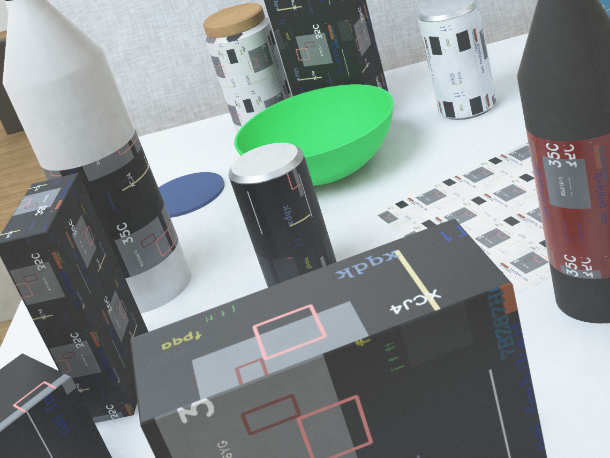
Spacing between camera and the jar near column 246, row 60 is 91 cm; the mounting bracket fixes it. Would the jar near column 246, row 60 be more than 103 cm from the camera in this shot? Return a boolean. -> false
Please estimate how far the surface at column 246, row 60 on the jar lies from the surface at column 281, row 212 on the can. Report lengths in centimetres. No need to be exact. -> 31
